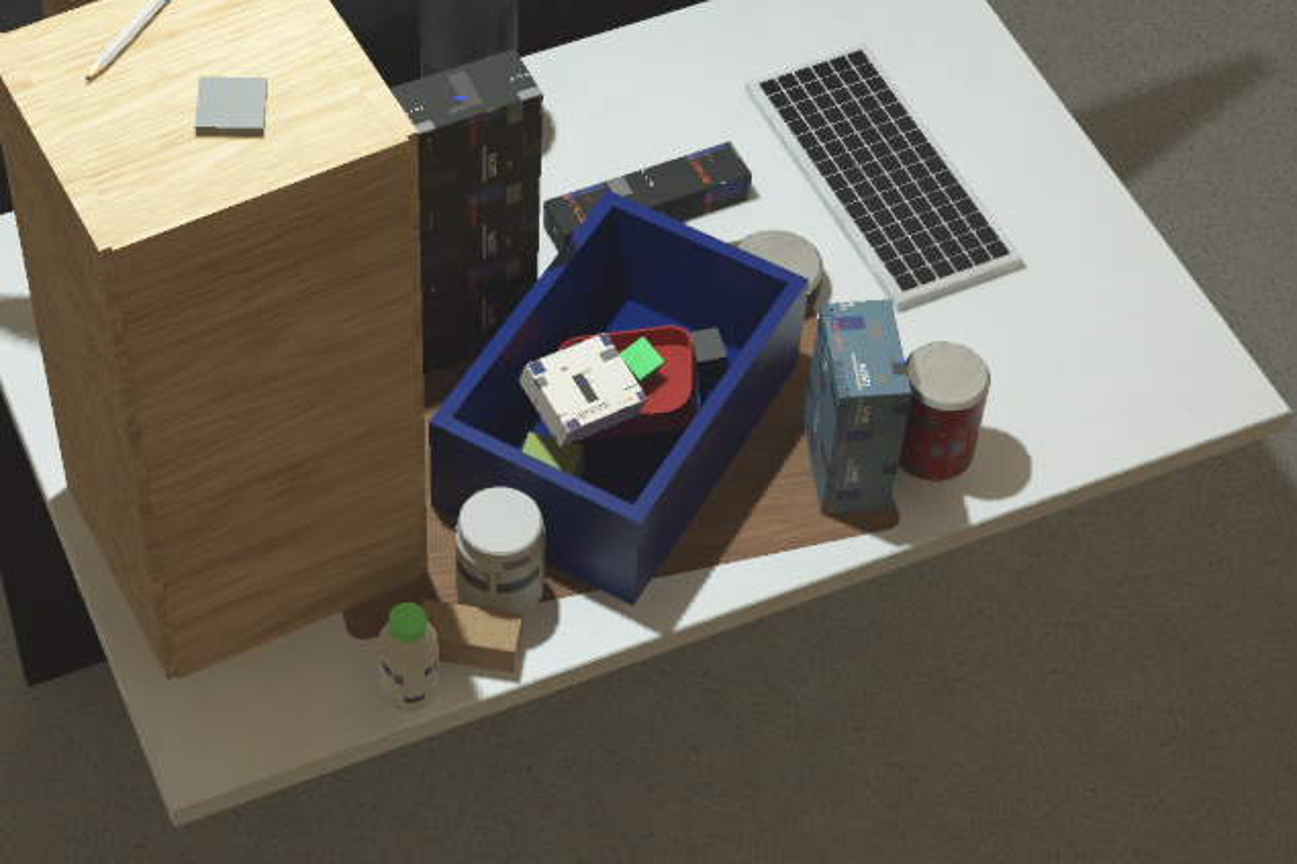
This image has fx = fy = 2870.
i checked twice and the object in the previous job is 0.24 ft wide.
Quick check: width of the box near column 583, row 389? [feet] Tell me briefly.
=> About 0.3 ft across.
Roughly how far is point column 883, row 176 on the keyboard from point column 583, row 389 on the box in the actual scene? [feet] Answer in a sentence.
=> The distance is about 1.5 ft.
